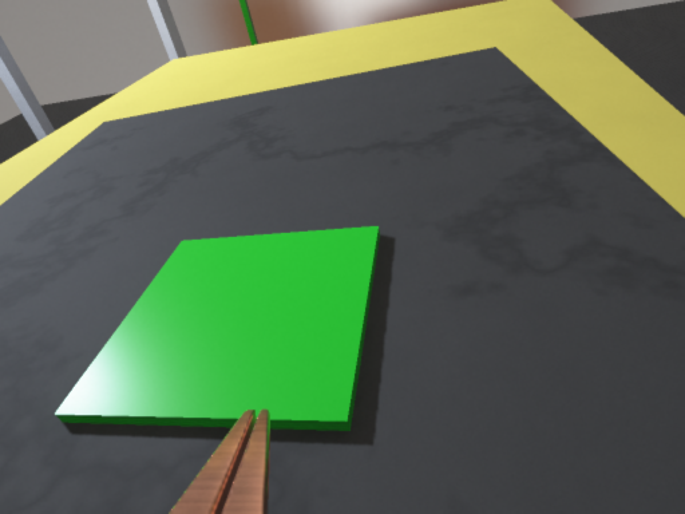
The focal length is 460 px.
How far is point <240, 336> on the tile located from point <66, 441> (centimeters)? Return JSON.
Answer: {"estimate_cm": 6.1}
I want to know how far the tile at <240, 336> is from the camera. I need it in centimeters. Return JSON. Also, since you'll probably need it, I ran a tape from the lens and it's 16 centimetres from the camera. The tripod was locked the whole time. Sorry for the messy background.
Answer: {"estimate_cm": 16}
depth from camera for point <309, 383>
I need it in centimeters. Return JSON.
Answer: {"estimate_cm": 13.8}
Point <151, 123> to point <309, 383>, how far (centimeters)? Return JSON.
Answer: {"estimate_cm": 35.8}
